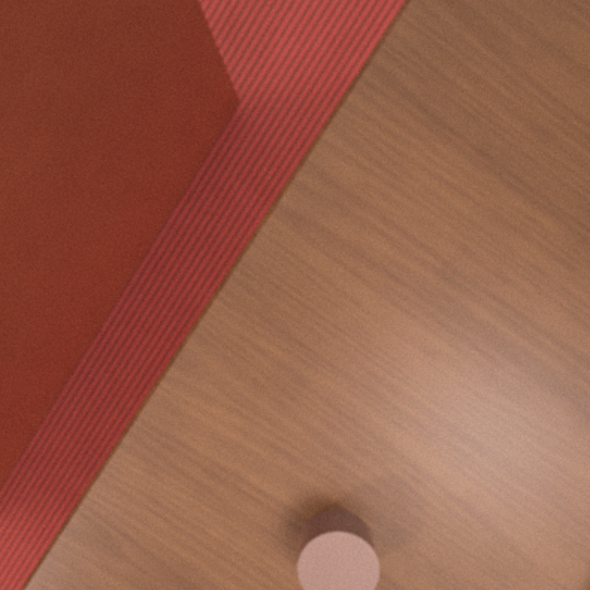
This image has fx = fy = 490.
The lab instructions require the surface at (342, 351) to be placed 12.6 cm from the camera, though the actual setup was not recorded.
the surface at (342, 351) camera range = 19.1 cm
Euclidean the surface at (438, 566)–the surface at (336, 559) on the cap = 4.8 cm
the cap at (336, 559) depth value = 17.7 cm
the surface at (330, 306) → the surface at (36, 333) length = 81 cm
